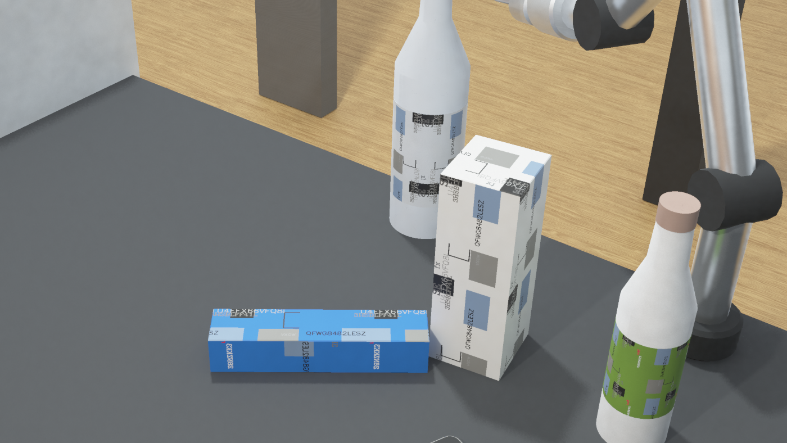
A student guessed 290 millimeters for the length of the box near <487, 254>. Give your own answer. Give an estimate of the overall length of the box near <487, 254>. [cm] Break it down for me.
Distance ≈ 94.1 cm
Opposite edges: (469, 370), (499, 141)
Apparent size = √((499 - 469)² + (370 - 141)²) = 231 px
Focal length ≈ 1070 px
True size = distance · apparent size / focal length = 94.1 · 231 / 1070 = 20.3 cm
